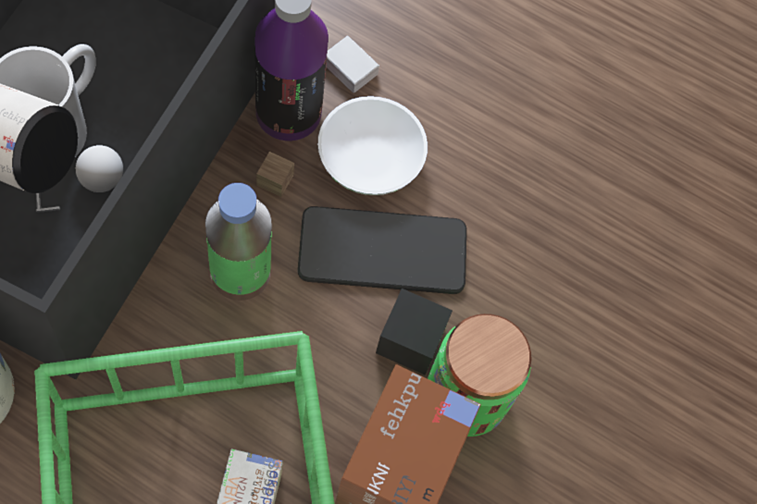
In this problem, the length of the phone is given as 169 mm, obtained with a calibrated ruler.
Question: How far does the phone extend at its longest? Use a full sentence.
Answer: The span of the phone along its longest direction is 169 mm.

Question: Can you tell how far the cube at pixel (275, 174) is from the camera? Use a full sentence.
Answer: The distance between the lens and the cube at pixel (275, 174) is 1262 mm.

